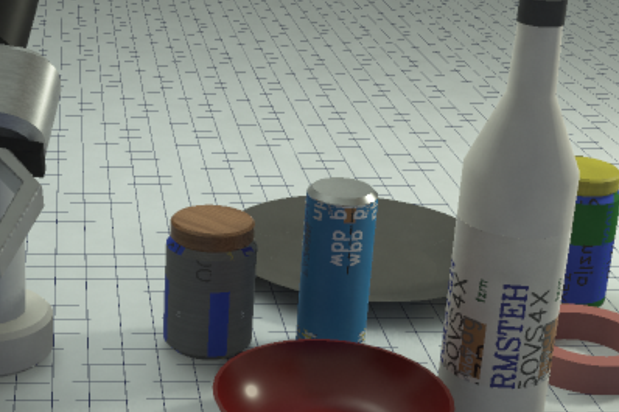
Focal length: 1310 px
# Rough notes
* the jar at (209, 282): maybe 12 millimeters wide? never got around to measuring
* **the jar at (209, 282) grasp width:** 66 millimeters
